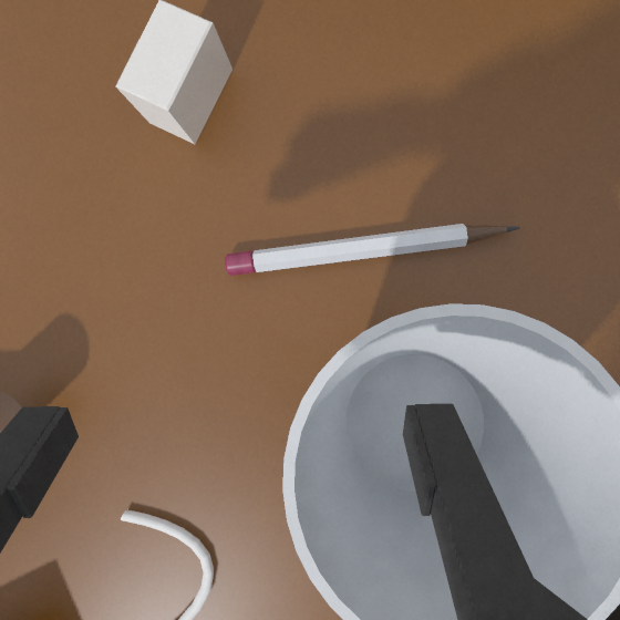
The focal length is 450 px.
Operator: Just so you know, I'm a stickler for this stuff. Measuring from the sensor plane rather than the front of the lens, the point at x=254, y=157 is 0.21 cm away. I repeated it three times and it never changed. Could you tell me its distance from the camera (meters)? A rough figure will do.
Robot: Roughly 0.21 meters. The 0.21 cm figure must have the wrong number or unit.
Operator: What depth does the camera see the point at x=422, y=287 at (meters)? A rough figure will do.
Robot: The camera is 0.2 meters from the point at x=422, y=287.
